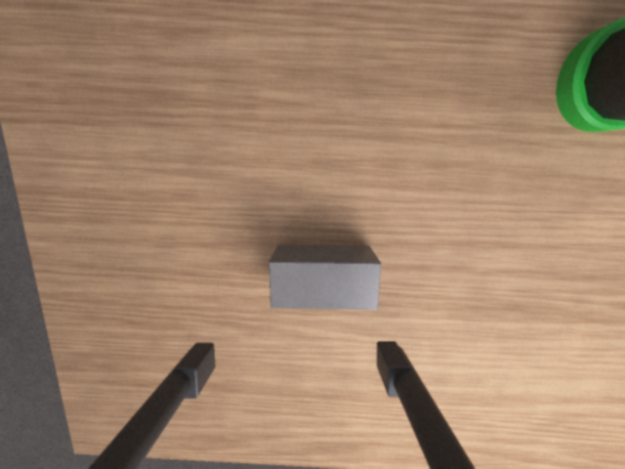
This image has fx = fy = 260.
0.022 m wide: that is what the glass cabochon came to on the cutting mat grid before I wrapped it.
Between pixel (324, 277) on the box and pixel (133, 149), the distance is 0.231 m.
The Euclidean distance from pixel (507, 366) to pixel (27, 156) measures 0.583 m.
